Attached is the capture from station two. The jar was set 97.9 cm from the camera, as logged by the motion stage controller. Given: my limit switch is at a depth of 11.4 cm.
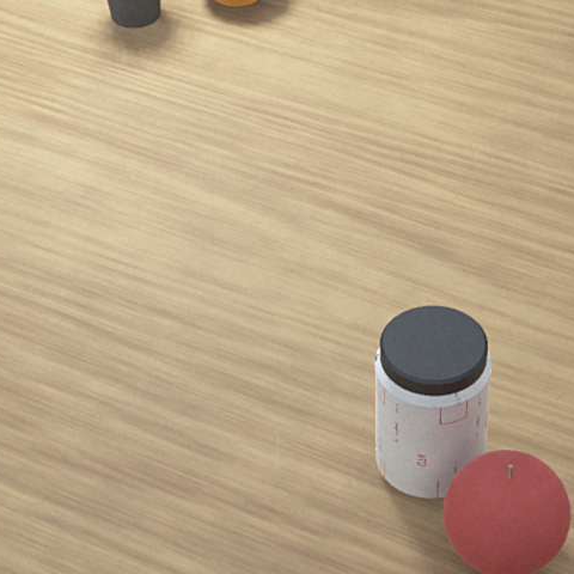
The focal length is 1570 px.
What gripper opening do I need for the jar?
Approx. 7.2 cm.

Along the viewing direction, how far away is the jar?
97.9 cm.

